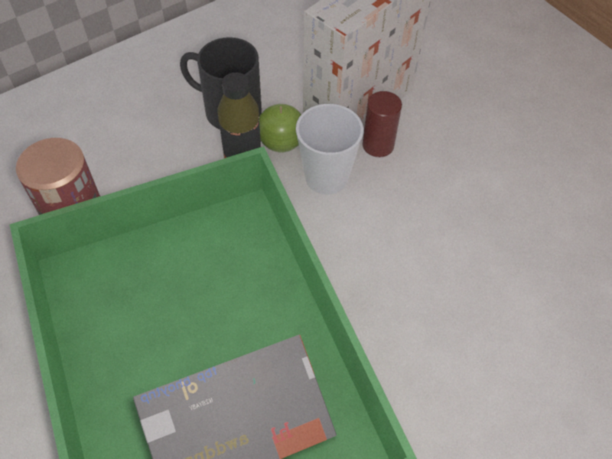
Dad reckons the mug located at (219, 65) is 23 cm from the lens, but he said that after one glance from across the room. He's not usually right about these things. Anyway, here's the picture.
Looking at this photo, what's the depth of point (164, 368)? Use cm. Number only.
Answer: 74
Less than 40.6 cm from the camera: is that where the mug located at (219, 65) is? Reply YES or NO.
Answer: NO.
